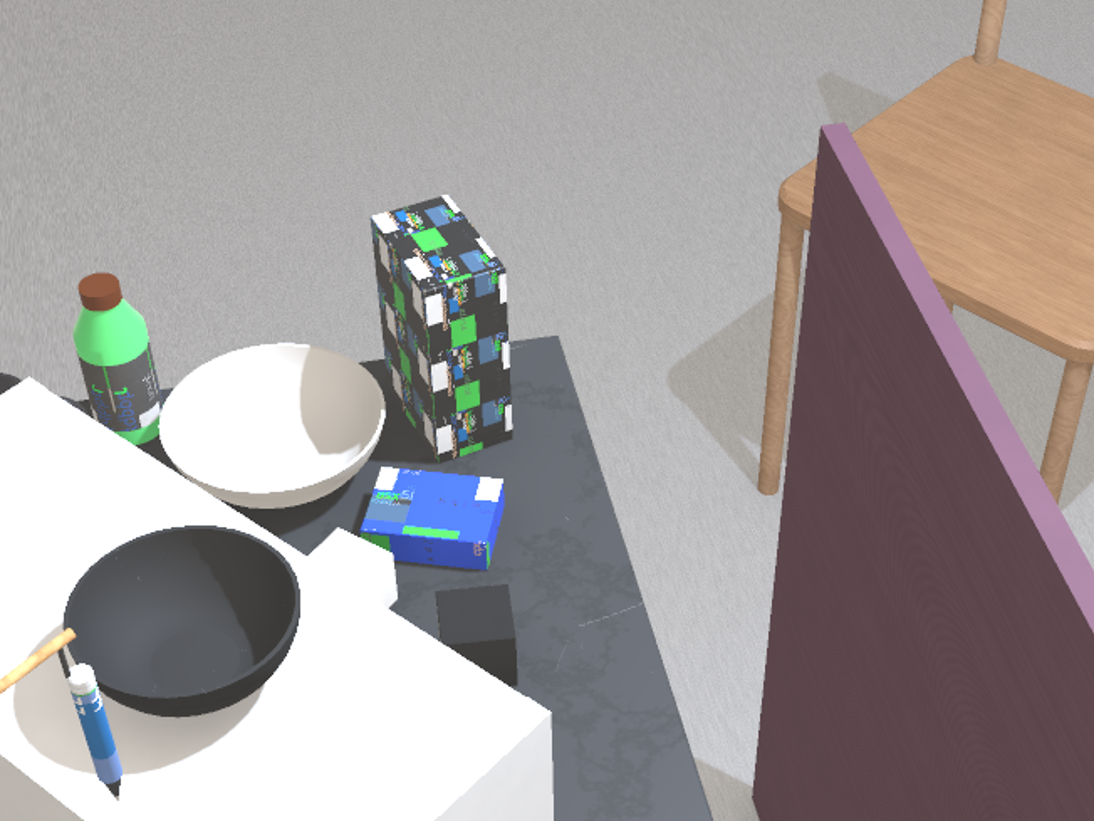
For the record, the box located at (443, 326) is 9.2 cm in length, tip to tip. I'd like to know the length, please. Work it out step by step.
Actual size = 9.2 cm (given)
There's nothing to calculate: the length is 9.2 cm.
